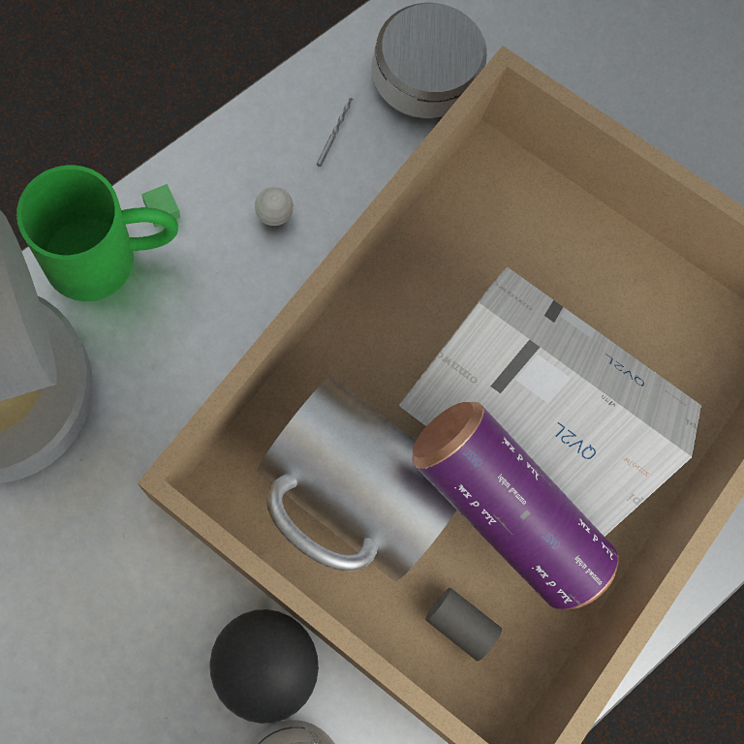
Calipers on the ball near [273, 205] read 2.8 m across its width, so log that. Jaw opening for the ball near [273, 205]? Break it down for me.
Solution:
2.8 m can't be right, so I'll go by the picture.
Distance ≈ 67.8 cm
Opposite edges: (255, 206), (293, 206)
Size in pixels = 293 − 255 = 38 px
Focal length ≈ 920 px
Real size = distance × size in pixels / focal length = 67.8 × 38 / 920 = 2.8 cm
